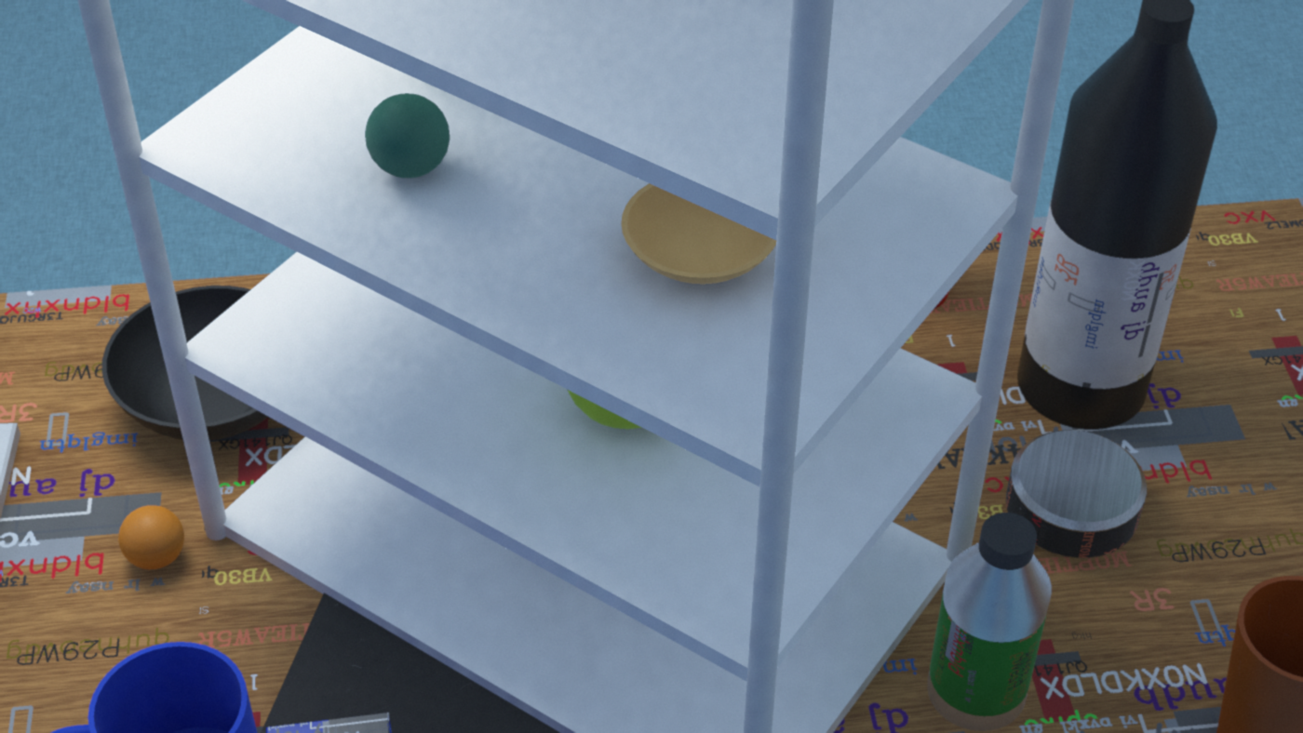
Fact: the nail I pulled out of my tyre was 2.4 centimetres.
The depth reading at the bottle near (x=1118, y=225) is 120.9 centimetres.
